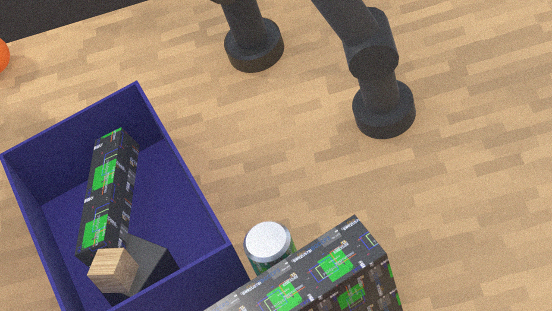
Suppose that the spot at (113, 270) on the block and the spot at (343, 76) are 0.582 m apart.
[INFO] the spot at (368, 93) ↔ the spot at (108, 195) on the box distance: 0.451 m
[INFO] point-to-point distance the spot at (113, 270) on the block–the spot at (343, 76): 0.582 m
